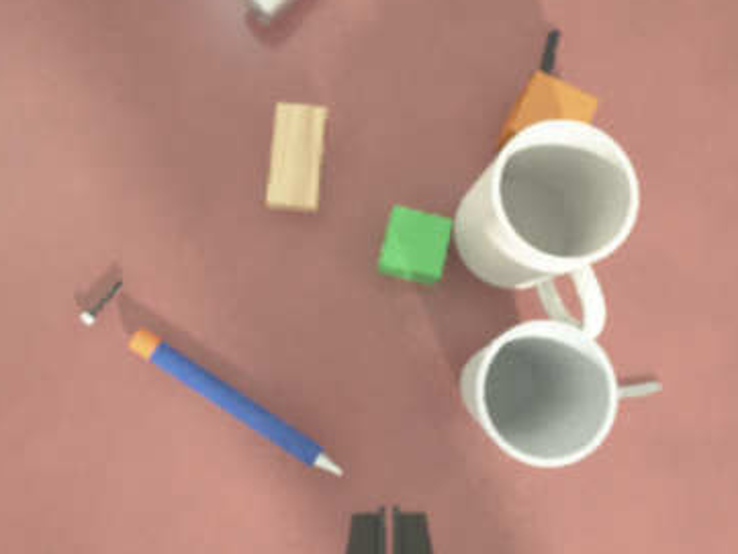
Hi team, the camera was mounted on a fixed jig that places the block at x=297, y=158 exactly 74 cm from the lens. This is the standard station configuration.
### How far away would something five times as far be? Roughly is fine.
It works out to 370 cm.

